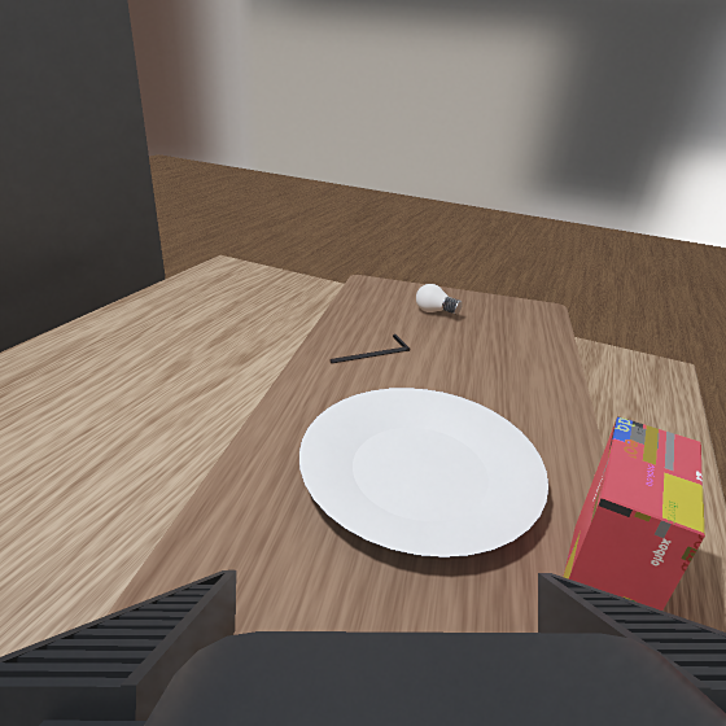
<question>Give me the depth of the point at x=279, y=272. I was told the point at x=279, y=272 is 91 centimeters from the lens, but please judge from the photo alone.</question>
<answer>About 69 centimeters from the camera.</answer>
